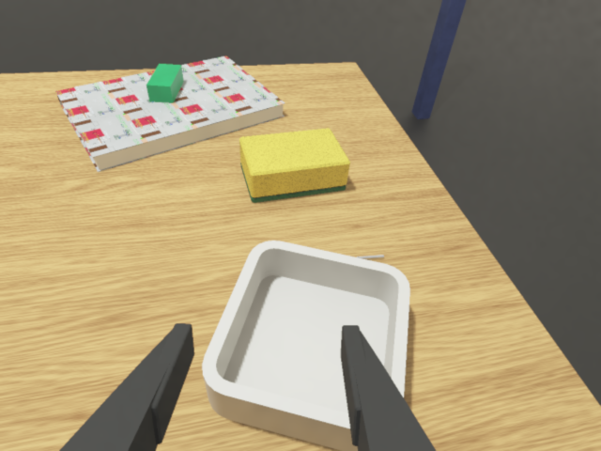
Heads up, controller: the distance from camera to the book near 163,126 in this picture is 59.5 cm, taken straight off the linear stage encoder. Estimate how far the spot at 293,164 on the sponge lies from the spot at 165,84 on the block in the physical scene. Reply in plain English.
It comes to 26.5 cm.

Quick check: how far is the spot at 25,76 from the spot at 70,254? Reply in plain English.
It comes to 45.9 cm.

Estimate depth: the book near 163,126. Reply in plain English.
It's 59.5 cm.

